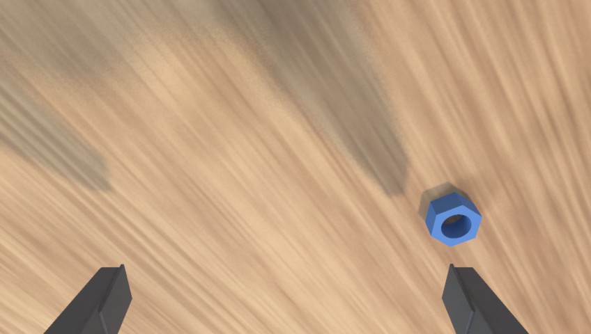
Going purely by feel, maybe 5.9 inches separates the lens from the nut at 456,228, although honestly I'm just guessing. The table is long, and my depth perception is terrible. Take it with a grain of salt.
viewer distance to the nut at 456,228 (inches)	6.3
